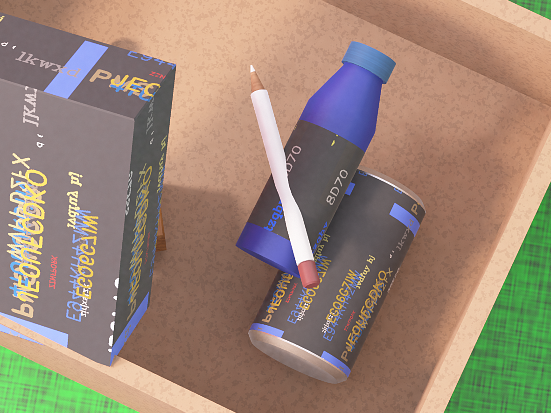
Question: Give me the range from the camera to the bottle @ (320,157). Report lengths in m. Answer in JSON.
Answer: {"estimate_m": 1.29}

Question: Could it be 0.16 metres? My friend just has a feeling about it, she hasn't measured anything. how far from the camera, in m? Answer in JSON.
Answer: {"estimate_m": 1.29}

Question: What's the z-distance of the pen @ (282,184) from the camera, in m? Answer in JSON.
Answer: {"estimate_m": 1.29}

